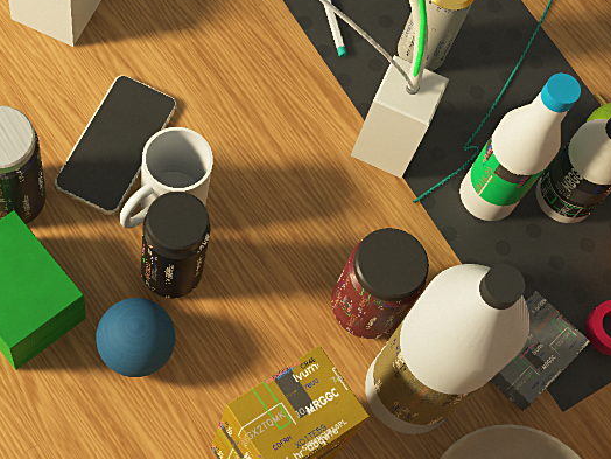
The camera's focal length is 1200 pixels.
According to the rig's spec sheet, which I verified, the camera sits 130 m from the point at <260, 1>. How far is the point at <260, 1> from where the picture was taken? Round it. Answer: That 130 m doesn't fit this picture. I'd estimate 131 centimetres.
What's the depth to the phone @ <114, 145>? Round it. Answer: 121 centimetres
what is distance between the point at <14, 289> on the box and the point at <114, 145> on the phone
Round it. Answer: 21 centimetres
